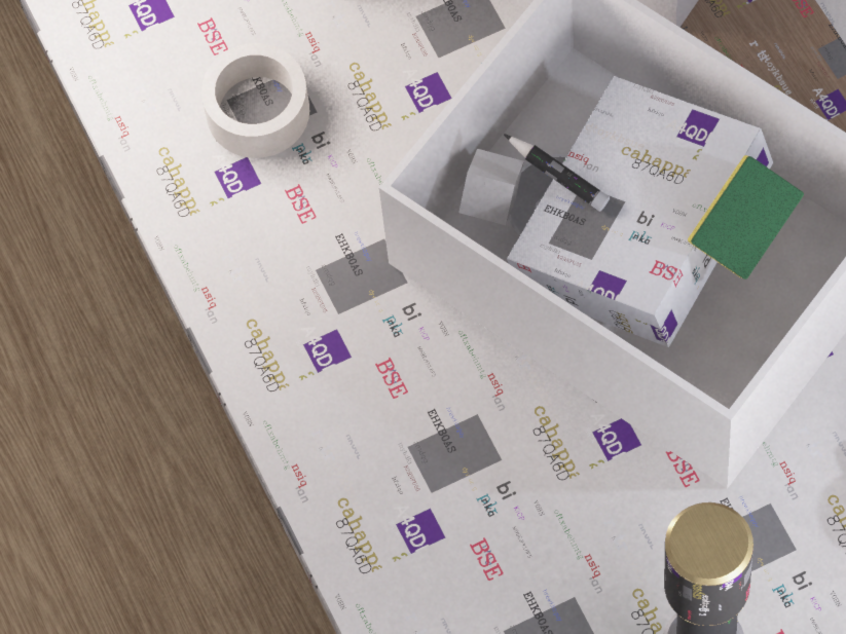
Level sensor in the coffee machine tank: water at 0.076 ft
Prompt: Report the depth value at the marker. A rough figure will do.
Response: 13 ft, roughly.

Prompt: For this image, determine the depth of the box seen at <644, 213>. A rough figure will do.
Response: It's roughly 13 ft from the lens.

